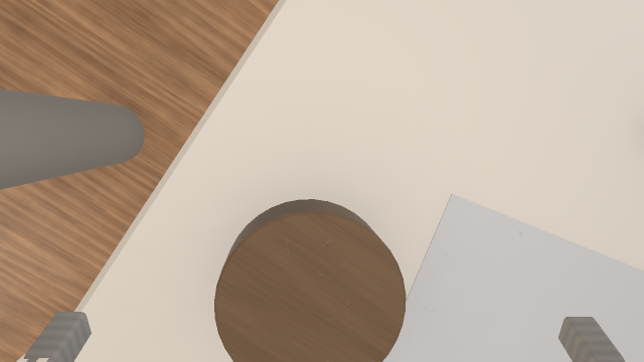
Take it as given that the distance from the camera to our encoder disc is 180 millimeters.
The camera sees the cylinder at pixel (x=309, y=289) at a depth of 114 millimeters.
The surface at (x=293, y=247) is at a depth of 113 millimeters.
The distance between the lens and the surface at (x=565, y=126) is 136 millimeters.
